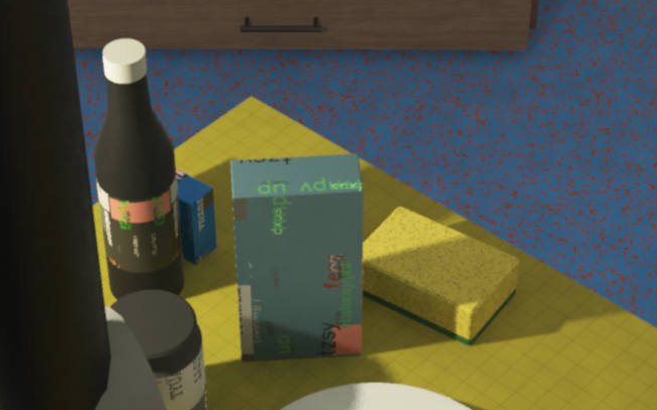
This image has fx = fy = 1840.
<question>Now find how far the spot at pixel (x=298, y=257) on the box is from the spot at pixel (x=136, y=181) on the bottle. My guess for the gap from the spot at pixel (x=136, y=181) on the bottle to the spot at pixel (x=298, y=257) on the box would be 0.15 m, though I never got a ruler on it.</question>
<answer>0.13 m</answer>
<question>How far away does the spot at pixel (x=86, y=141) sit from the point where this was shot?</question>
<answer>3.03 m</answer>
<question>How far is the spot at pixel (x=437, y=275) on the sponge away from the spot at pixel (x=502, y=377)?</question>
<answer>0.09 m</answer>
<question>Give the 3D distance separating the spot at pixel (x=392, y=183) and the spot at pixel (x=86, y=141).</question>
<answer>1.55 m</answer>
